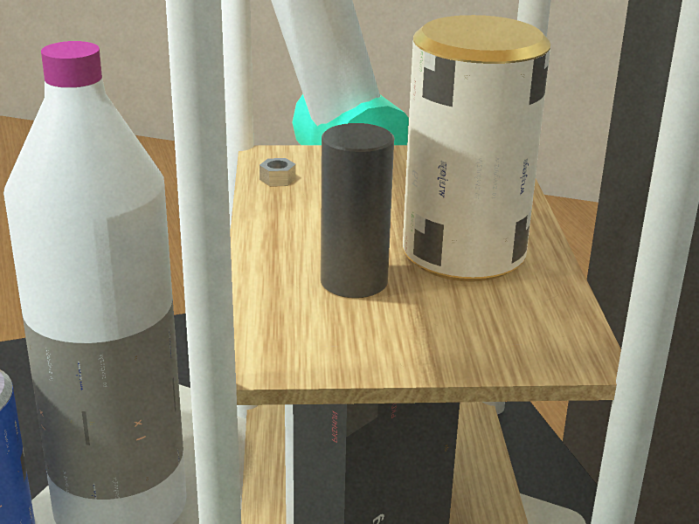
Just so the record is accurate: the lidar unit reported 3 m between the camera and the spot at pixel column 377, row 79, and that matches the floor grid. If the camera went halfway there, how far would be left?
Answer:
1.5 m
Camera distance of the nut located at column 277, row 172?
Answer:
Approx. 0.656 m
